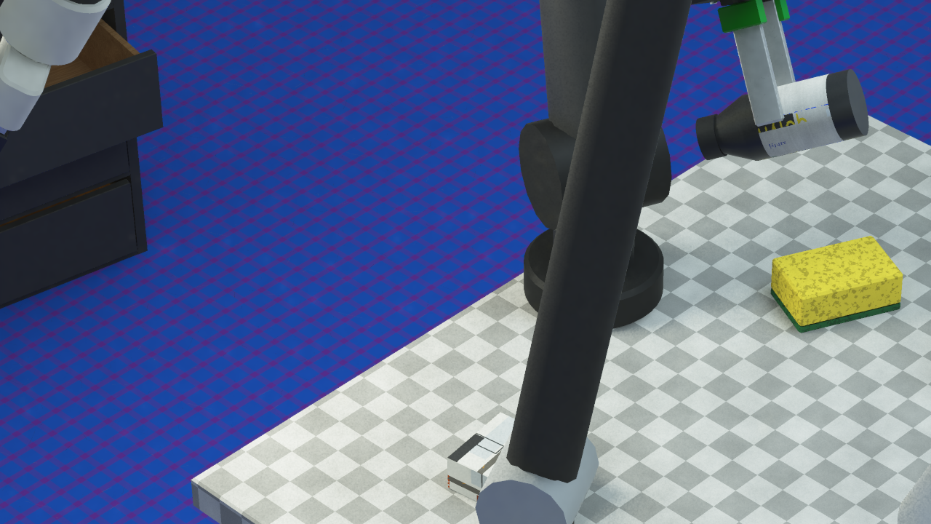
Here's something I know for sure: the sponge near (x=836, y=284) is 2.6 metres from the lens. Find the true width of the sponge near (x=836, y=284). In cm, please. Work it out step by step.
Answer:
Depth = 260.0 cm (from the question)
Edges: (827, 246), (845, 322)
Span in the image = sqrt((845 - 827)^2 + (322 - 246)^2) = 78 px
Focal length ≈ 3130 px
Physical span = depth * span in the image / focal length = 260.0 * 78 / 3130 = 6.5 cm
